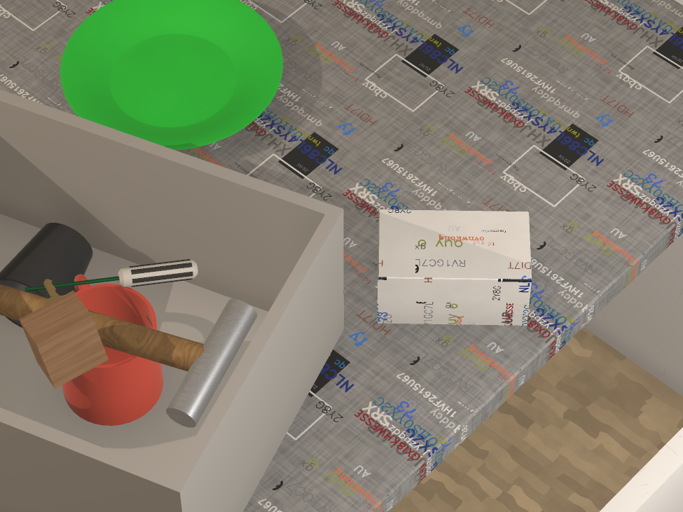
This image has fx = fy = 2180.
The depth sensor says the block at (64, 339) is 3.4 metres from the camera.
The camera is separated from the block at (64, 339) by 3.4 metres.
